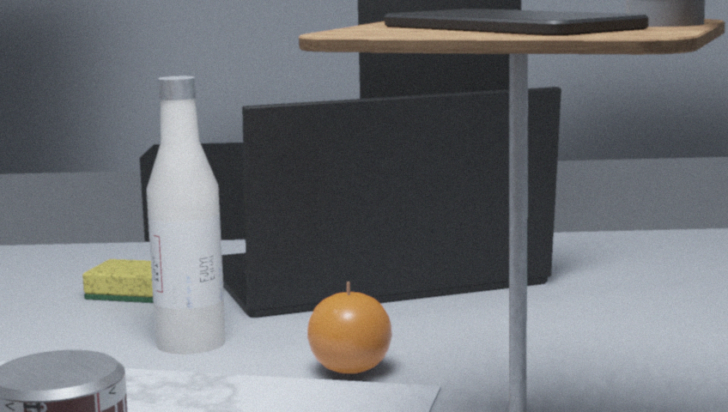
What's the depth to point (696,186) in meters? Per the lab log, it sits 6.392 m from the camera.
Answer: 6.392 m
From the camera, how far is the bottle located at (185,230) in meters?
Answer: roughly 1.333 m
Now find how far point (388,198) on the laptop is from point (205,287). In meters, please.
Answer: roughly 0.275 m
